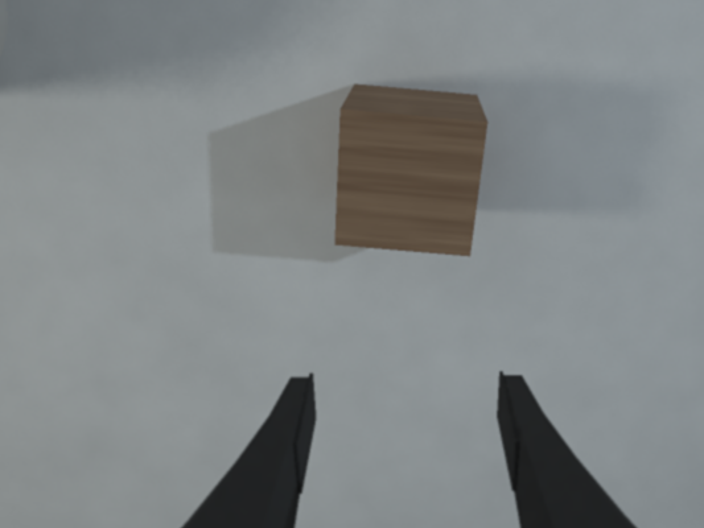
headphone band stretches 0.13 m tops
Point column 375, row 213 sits 0.23 m from the camera.
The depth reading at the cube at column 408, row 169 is 0.22 m.
